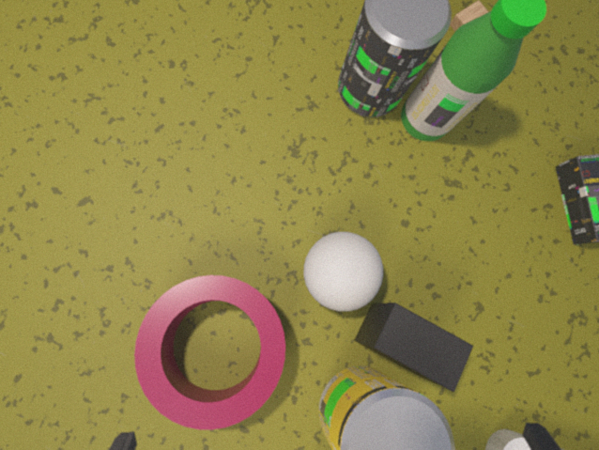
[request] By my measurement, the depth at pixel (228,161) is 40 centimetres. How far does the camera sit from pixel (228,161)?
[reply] 40 centimetres from the camera.
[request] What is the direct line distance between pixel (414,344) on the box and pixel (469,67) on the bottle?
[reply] 20.7 centimetres
